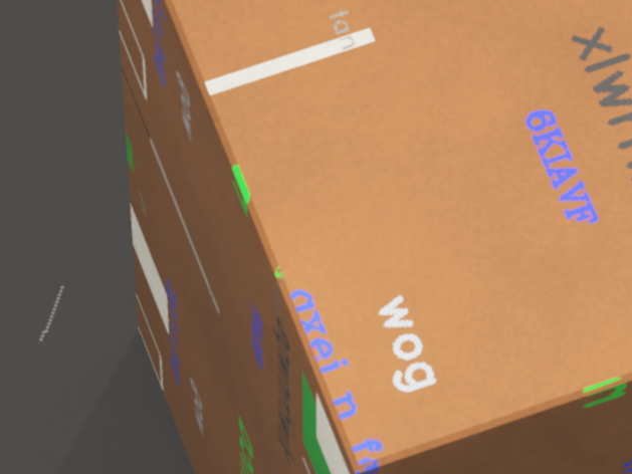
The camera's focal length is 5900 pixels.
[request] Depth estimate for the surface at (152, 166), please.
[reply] Approx. 88.9cm
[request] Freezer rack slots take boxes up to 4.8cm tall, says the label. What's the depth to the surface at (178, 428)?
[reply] Approx. 96.5cm
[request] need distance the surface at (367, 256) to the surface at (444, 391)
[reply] Approx. 2.2cm
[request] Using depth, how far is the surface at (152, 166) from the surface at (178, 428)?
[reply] Approx. 8.7cm
